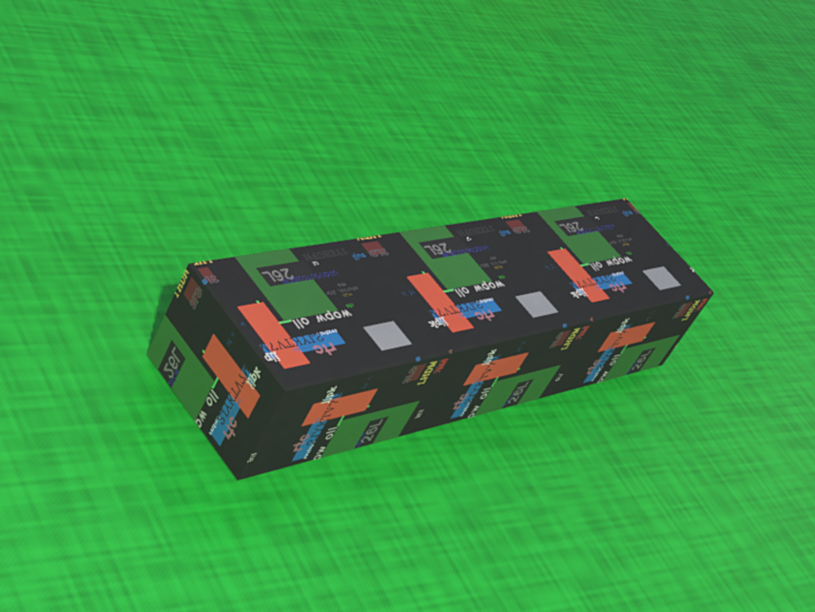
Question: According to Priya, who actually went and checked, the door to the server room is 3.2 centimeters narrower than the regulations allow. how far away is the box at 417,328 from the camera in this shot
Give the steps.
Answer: Actual span ≈ 5.9 cm
Edge pixels: (405, 231), (456, 419)
Span in pixels = √((456 - 405)² + (419 - 231)²) = 195 px
Focal length ≈ 1660 px
Distance = focal length × actual span / span in pixels = 1660 × 5.9 / 195 = 50.2 cm
